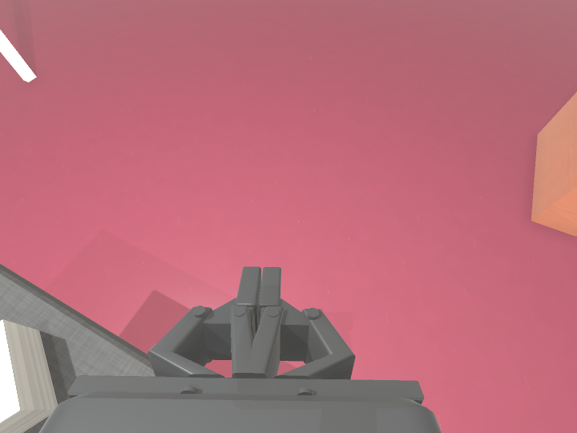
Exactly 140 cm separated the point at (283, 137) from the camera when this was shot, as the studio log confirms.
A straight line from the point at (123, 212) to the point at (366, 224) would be 94.7 cm long.
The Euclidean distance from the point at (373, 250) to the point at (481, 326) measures 40.1 cm.
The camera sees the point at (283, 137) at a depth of 140 cm.
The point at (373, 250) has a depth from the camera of 109.2 cm.
